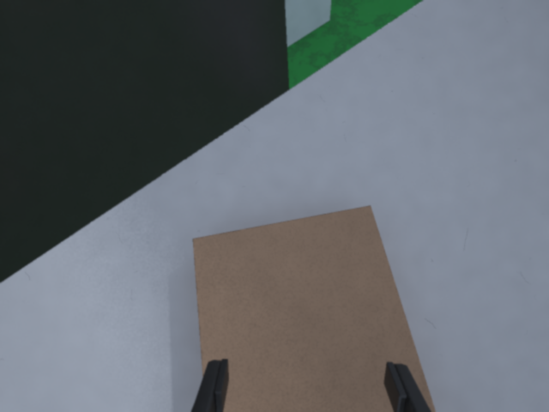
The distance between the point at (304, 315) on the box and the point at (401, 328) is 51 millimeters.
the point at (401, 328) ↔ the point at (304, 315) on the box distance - 51 millimeters.
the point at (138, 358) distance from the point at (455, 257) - 205 millimeters.
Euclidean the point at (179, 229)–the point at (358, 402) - 151 millimeters.
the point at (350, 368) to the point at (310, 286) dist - 45 millimeters.
